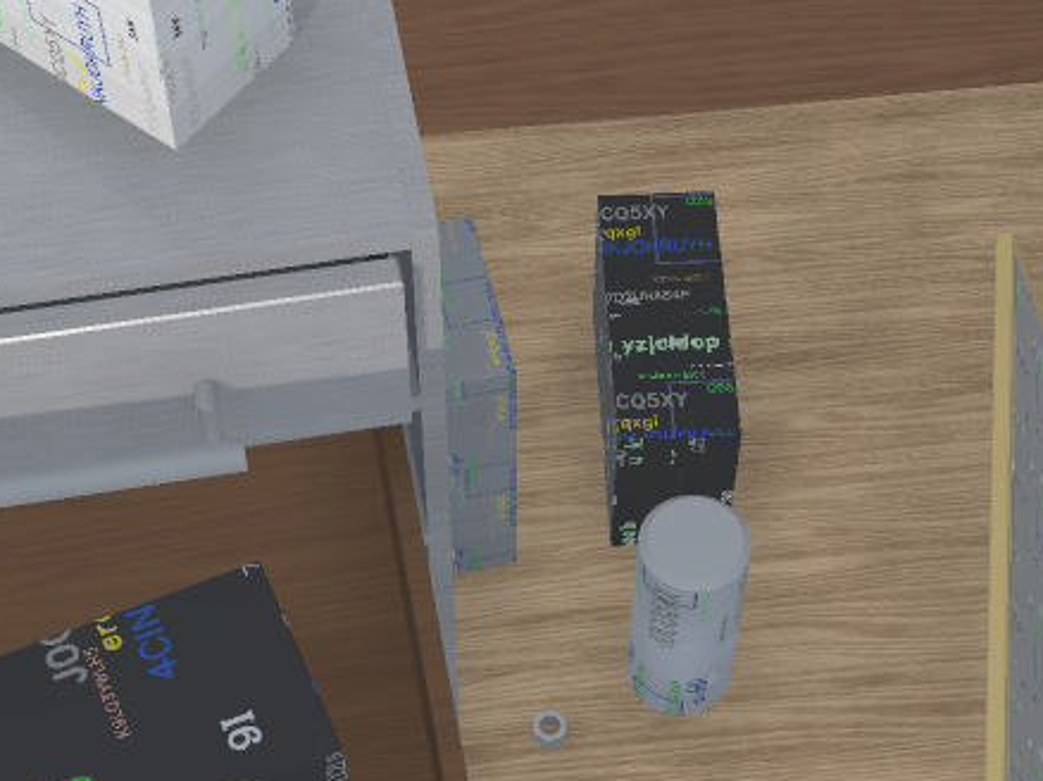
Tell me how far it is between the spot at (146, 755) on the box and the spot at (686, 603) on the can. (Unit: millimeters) 371 millimeters.
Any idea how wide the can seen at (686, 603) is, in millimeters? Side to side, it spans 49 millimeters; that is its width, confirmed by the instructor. 49 millimeters.
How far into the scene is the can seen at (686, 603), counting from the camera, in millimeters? 1108 millimeters.
